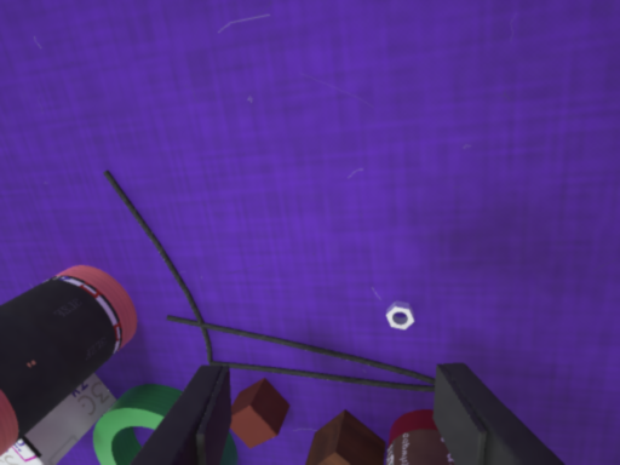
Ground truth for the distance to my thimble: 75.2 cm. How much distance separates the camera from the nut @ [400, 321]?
I'd estimate 21.7 cm.
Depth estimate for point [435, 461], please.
20.5 cm.
